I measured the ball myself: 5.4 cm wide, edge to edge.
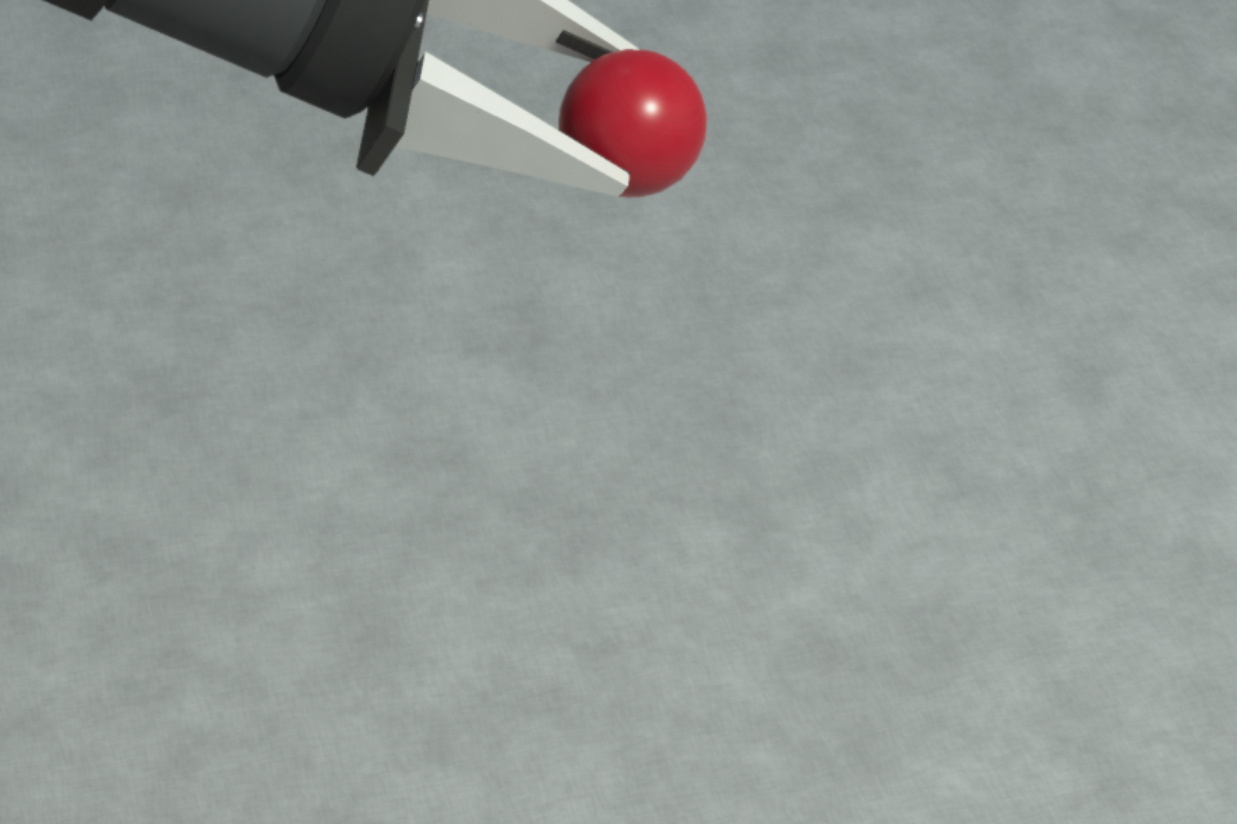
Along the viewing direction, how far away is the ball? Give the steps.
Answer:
Actual size: about 5.4 cm (as stated)
Endpoints: (590, 64), (686, 172)
Size in the image = sqrt((686 - 590)^2 + (172 - 64)^2) = 144 px
Focal length: about 2830 px
Depth = focal length * actual size / size in the image = 2830 * 5.4 / 144 = 106.1 cm
